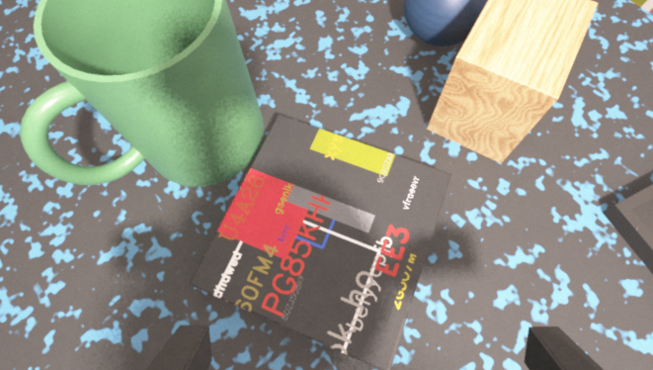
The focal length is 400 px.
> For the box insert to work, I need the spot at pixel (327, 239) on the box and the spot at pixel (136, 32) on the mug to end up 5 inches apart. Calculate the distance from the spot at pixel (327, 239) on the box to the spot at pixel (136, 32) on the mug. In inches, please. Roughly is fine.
6 inches.
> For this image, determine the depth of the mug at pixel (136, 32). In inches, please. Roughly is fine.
9 inches.
